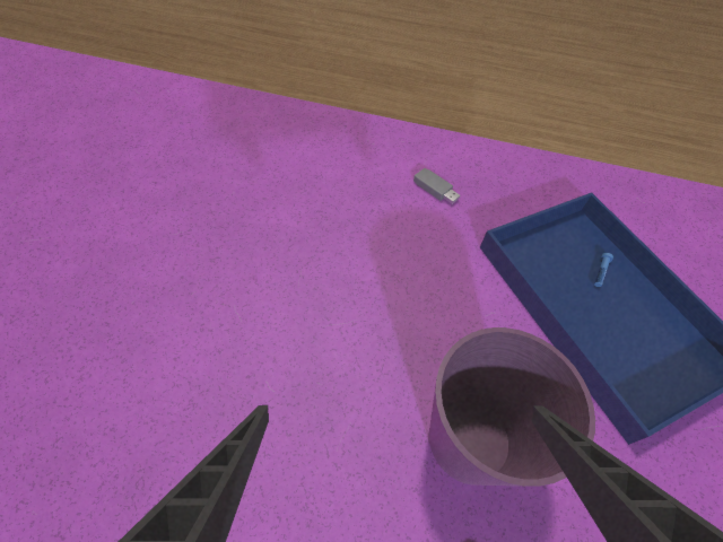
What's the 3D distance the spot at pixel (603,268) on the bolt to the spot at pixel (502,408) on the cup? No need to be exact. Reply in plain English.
I get 7 inches.
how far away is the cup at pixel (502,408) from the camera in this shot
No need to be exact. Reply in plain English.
Its depth is about 12 inches.
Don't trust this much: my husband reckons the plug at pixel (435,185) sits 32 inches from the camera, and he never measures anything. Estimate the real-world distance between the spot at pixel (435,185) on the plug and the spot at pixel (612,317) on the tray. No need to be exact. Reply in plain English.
Approximately 8 inches.
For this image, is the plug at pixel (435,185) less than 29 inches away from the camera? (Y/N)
Y
